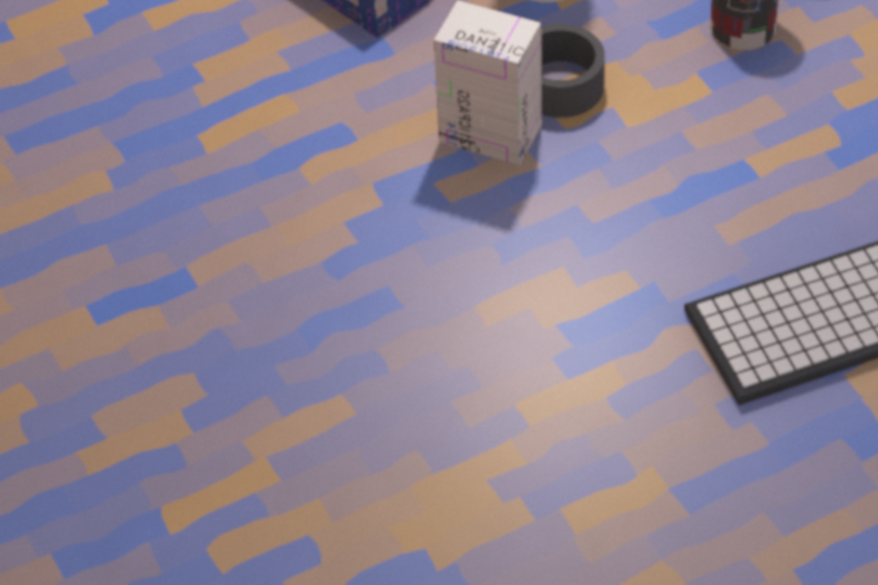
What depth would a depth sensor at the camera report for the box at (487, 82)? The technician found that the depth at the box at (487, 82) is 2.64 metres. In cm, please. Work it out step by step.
Depth = 264.0 cm, as given
Answer: 264.0 cm
